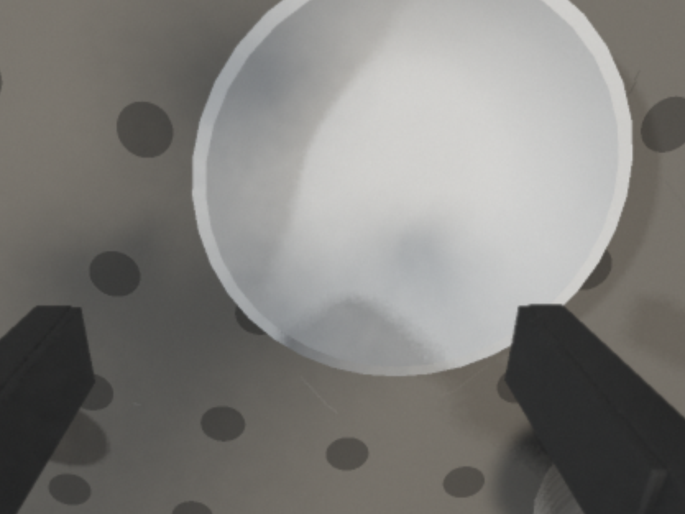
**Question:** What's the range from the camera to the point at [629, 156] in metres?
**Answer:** 0.113

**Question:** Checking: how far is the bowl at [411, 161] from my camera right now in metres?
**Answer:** 0.131

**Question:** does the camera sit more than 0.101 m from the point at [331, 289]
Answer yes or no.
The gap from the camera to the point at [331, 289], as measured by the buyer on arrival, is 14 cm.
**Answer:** yes

